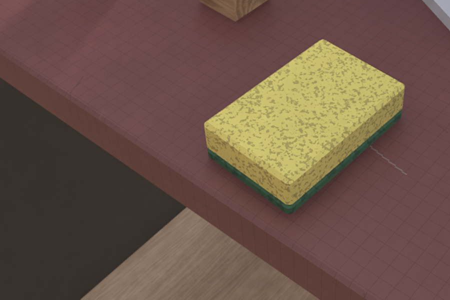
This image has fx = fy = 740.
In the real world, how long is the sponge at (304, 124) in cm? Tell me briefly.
I make the sponge at (304, 124) about 9.1 cm.
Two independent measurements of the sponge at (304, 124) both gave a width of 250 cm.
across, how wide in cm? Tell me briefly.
About 6.1 cm, going by the photo. Is 250 cm a typo?
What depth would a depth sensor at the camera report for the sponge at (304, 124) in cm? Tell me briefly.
35.9 cm, roughly.
